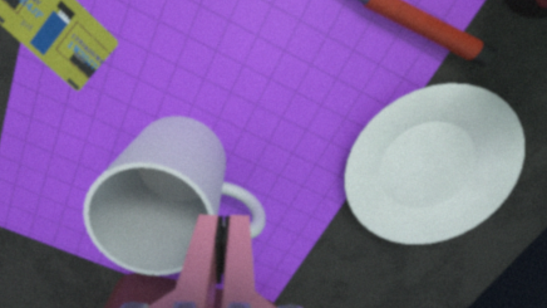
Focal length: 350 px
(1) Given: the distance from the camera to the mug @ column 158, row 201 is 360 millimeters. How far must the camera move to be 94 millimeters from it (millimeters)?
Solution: That would be 266 millimeters.
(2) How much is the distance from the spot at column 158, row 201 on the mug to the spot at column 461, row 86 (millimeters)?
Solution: Straight-line distance, the spot at column 158, row 201 on the mug to the spot at column 461, row 86: 312 millimeters.
